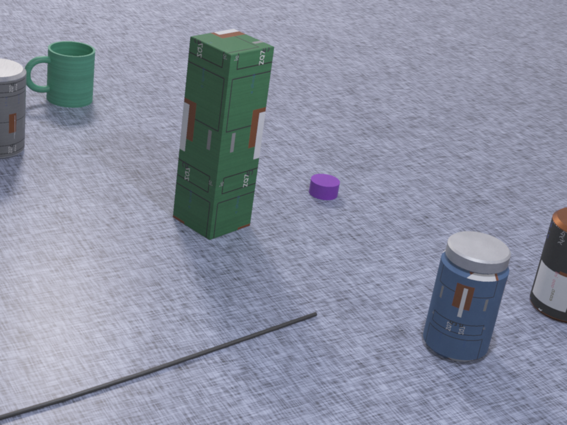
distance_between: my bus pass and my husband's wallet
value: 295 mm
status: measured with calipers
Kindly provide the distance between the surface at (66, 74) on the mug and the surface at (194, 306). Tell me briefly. Roughly 531 mm.
